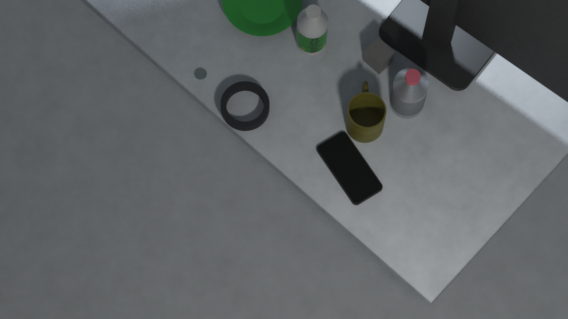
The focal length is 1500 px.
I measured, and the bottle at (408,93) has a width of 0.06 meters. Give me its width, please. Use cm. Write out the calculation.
Real size: about 6.0 cm (from the question)
There's nothing to calculate: the width is 6.0 cm.
